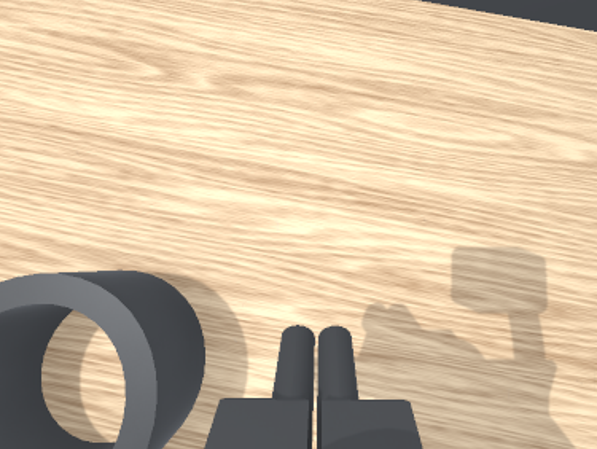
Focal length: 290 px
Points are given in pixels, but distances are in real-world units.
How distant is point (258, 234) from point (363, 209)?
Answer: A string stretched from point (363, 209) to point (258, 234) would measure 0.065 meters.
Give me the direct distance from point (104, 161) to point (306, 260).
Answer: The straight-line distance between point (104, 161) and point (306, 260) is 0.139 meters.
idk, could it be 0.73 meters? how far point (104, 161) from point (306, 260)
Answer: A string stretched from point (104, 161) to point (306, 260) would measure 0.139 meters.
